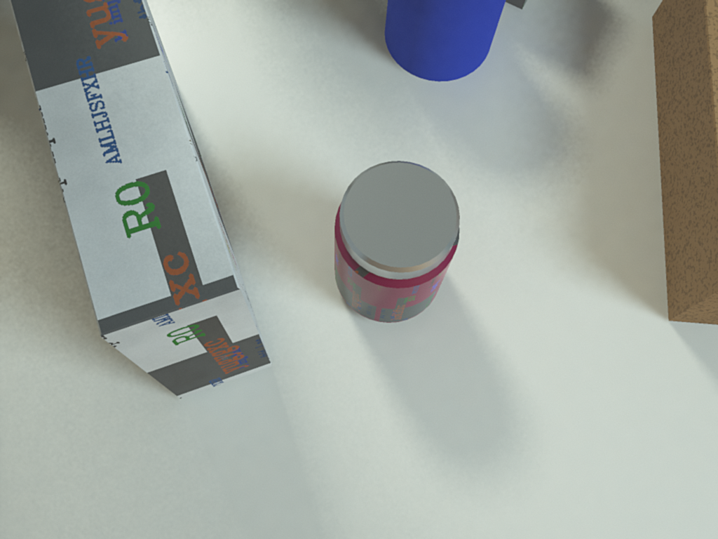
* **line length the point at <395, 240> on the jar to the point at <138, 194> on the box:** 12.8 centimeters
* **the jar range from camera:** 37.9 centimeters
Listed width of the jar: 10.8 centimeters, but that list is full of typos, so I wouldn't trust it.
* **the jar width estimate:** 6.4 centimeters
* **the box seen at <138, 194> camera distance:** 31.4 centimeters
